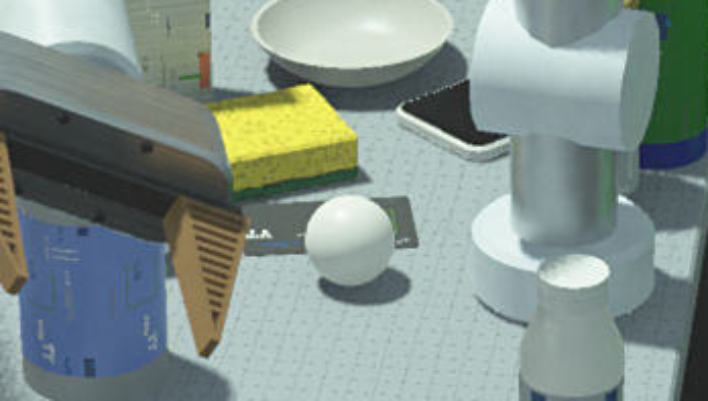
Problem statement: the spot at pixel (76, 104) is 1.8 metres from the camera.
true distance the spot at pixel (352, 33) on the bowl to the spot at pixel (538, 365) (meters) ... 0.63
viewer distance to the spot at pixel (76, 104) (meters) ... 1.8
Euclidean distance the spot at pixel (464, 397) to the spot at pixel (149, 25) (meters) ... 0.39
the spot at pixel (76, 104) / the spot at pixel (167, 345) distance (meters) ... 0.56
